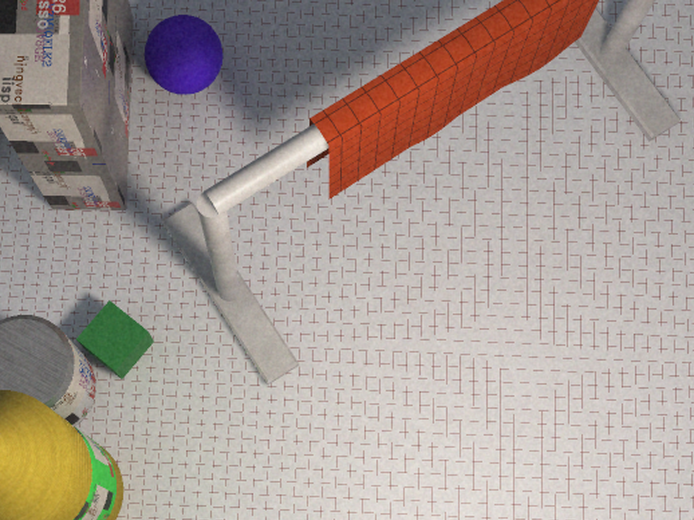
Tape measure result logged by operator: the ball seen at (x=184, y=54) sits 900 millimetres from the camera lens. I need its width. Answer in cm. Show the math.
Distance from the camera ≈ 90.0 cm (from the question)
Edges: (145, 54), (221, 54)
Size in pixels = 221 - 145 = 76 px
Focal length ≈ 1210 px
Real size = distance from the camera * size in pixels / focal length = 90.0 * 76 / 1210 = 5.7 cm
